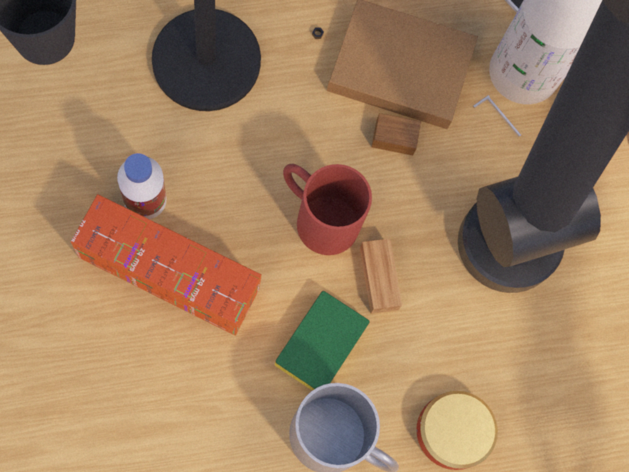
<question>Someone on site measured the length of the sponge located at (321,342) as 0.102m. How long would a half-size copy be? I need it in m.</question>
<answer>0.051</answer>
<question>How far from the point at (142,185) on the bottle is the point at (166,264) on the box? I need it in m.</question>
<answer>0.091</answer>
